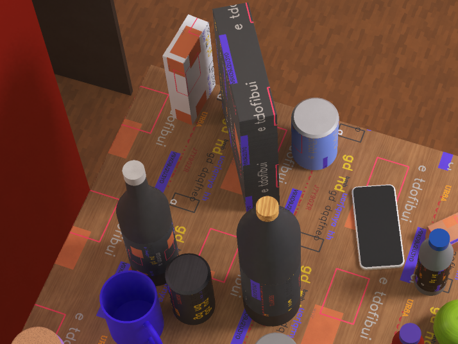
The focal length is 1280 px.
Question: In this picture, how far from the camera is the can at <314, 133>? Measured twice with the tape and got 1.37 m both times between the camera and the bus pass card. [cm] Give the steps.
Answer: Actual span: about 7.2 cm
Opposite edges: (291, 134), (337, 134)
Span in pixels = 337 - 291 = 46 px
Distance from the camera = focal length * actual span / span in pixels = 1280 * 7.2 / 46 = 200.3 cm
